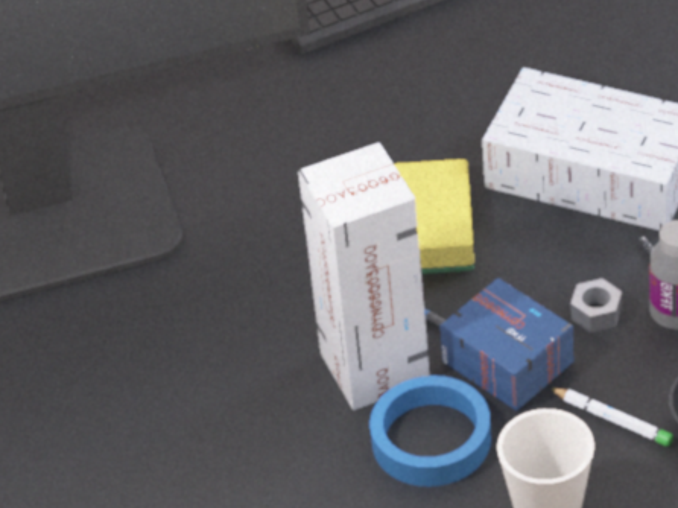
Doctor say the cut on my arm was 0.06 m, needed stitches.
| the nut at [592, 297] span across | 0.04 m |
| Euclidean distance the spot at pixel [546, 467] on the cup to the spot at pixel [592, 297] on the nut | 0.2 m |
